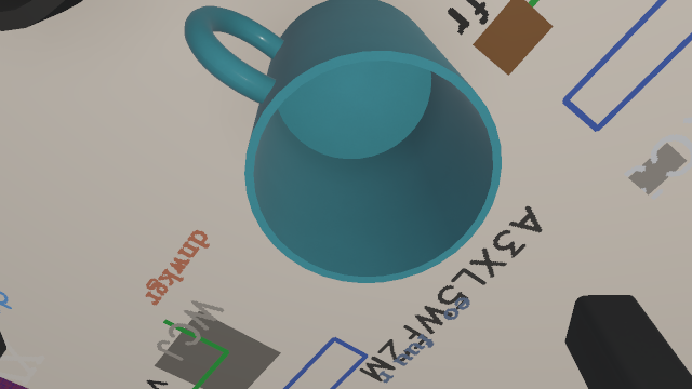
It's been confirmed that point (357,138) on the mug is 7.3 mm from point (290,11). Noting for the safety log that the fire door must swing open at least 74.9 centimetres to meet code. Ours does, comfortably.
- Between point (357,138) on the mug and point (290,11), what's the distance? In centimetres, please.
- That 7.3 mm doesn't fit this picture. I'd estimate 7.3 centimetres.
